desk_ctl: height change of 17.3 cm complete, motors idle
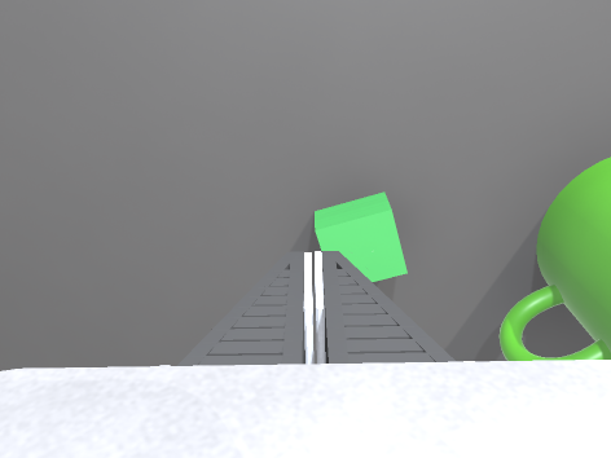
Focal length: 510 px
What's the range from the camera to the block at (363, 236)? 23.5 cm.
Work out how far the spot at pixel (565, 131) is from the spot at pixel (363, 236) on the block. 10.5 cm.
